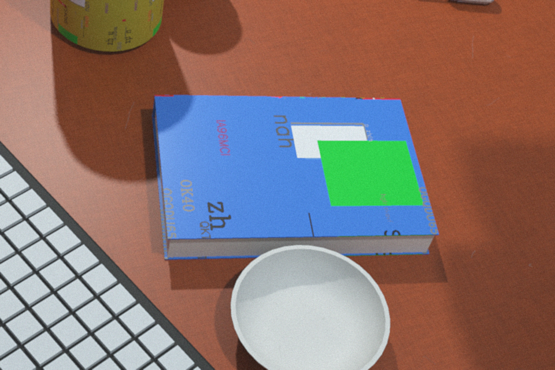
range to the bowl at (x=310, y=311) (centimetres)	68.1
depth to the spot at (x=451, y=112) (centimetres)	82.7
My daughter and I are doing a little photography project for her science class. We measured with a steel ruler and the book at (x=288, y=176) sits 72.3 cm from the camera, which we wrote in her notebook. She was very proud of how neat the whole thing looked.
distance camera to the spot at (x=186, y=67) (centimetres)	80.7
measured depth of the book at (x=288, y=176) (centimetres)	72.3
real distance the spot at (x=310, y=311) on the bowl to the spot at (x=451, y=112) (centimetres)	23.7
